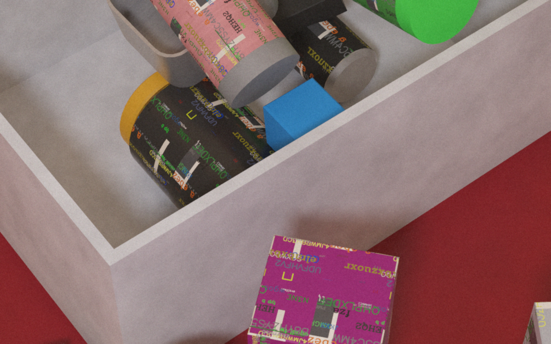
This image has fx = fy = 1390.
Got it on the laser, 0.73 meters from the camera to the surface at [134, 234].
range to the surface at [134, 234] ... 0.73 meters
